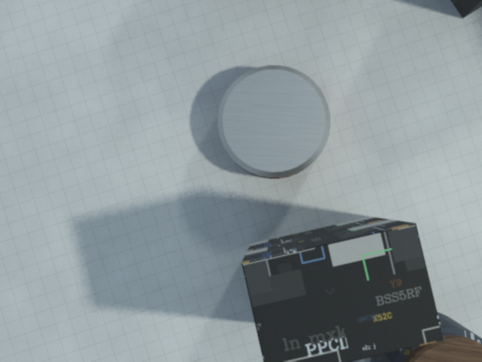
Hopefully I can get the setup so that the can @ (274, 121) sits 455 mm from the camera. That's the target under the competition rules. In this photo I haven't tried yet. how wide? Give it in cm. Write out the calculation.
Depth ≈ 50.8 cm
Opposite edges: (218, 122), (329, 122)
Apparent size = 329 − 218 = 111 px
Focal length ≈ 680 px
Actual size = depth × apparent size / focal length = 50.8 × 111 / 680 = 8.3 cm
